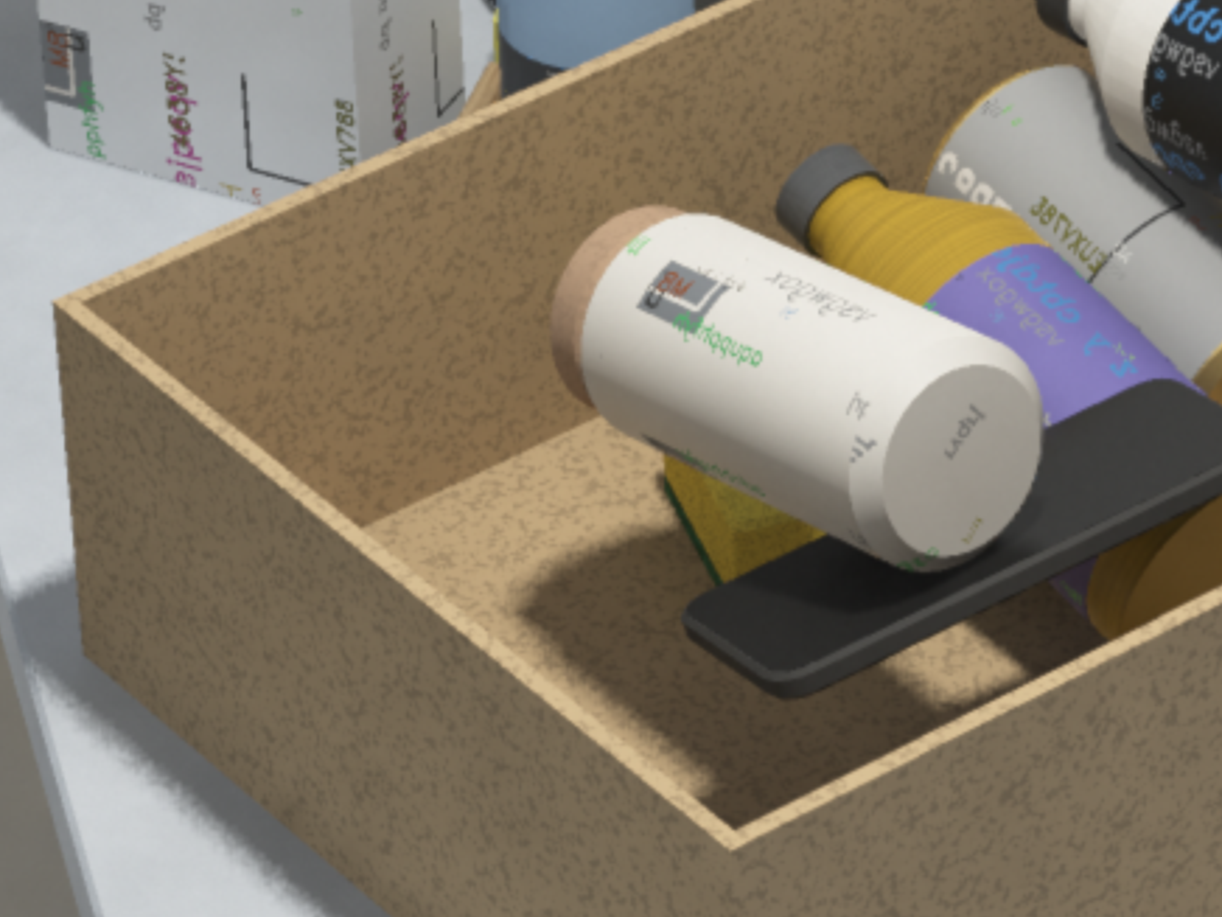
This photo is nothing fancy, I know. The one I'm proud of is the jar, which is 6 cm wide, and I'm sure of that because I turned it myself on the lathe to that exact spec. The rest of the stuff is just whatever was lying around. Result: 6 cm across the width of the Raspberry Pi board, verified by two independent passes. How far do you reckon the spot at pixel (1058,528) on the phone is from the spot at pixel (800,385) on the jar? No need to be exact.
8 cm
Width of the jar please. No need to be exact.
6 cm
